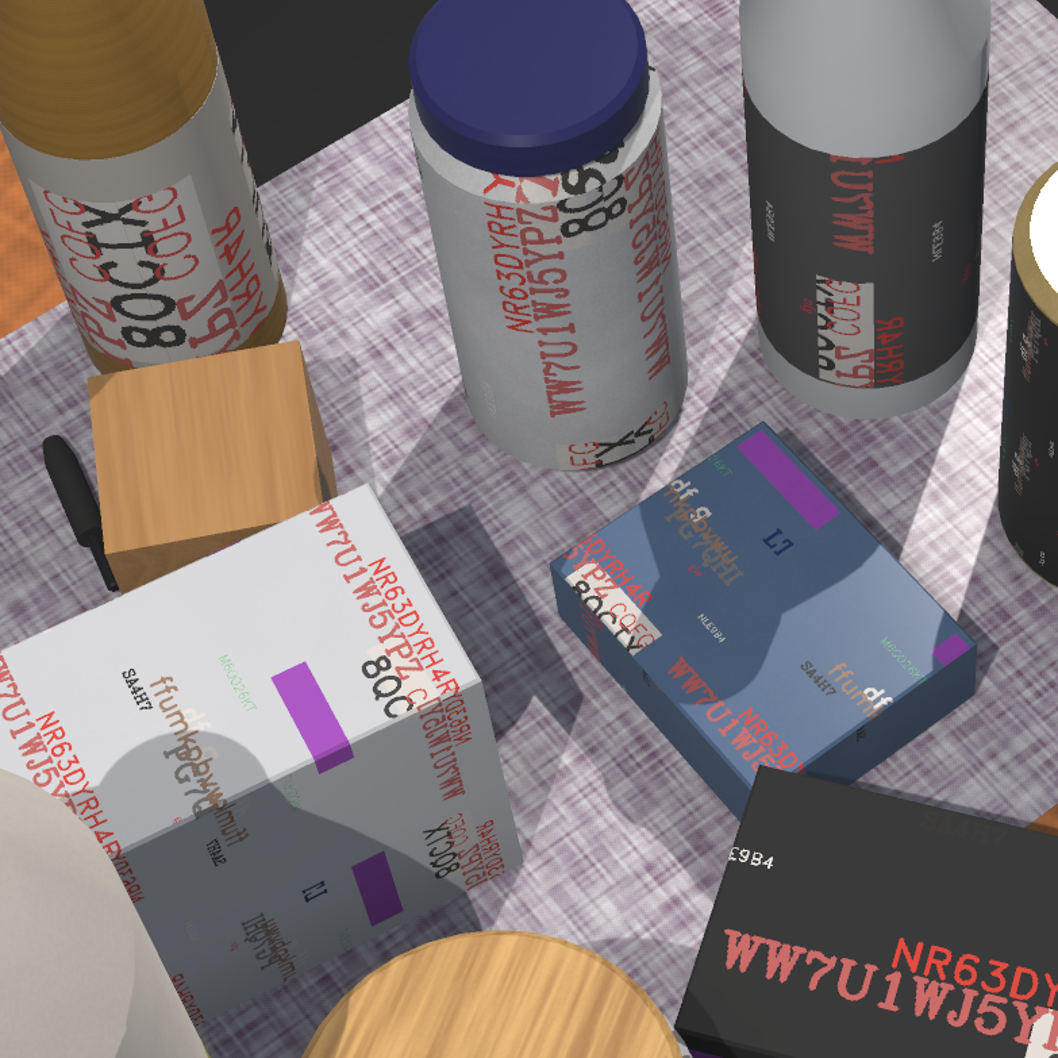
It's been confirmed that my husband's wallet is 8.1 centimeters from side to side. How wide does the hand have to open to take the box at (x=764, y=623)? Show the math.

Depth ≈ 78.1 cm
Edges: (650, 496), (882, 760)
Span in pixels = √((882 − 650)² + (760 − 496)²) = 351 px
Focal length ≈ 3020 px
Physical span = depth × span in pixels / focal length = 78.1 × 351 / 3020 = 9.1 cm
